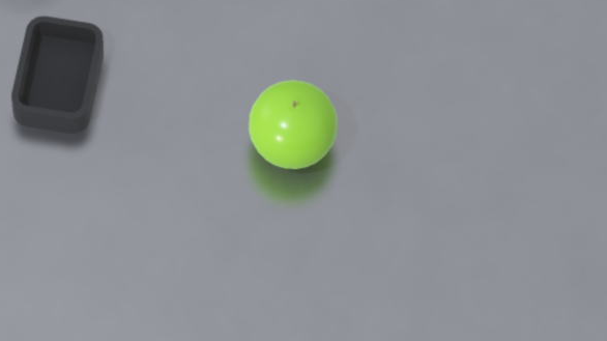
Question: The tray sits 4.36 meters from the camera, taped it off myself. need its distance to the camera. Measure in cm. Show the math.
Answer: Depth ≈ 436.0 cm (given)
So the depth is 436.0 cm.
